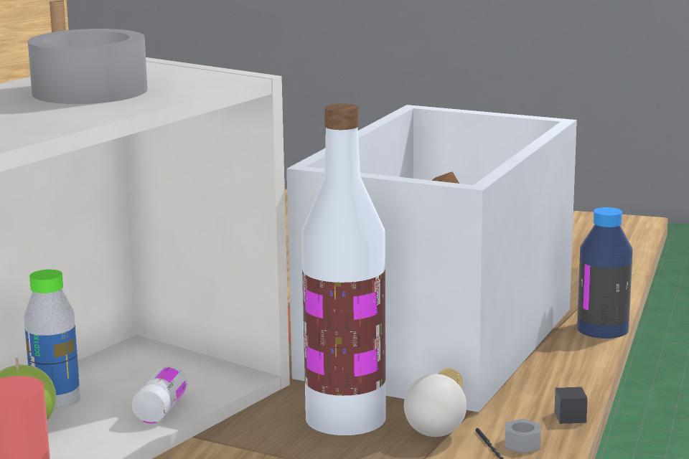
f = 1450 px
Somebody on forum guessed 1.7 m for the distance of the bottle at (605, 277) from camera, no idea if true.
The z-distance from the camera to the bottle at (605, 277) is 1.54 m.
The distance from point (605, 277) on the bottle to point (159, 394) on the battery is 0.51 m.
